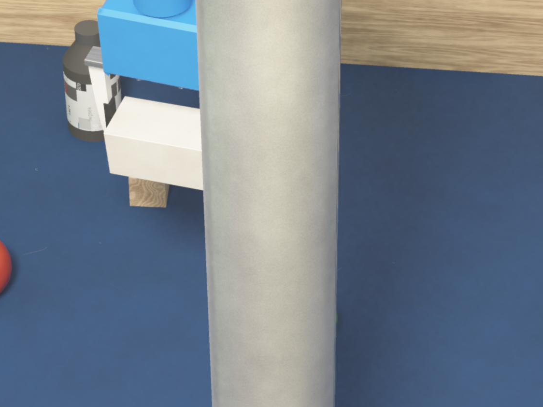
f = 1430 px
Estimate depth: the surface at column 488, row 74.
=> 66.3 inches
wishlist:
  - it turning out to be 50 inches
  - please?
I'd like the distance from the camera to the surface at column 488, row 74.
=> 66.3 inches
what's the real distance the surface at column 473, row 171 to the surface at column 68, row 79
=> 17.6 inches
